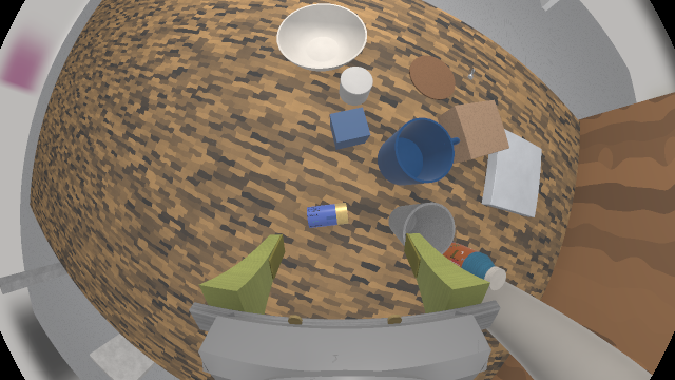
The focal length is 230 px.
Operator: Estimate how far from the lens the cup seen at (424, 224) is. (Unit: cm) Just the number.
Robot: 34
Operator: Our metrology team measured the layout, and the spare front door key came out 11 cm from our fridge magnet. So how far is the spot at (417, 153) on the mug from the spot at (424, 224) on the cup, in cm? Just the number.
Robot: 12.1
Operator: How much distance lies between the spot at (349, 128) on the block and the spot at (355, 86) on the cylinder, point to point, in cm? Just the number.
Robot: 7.4
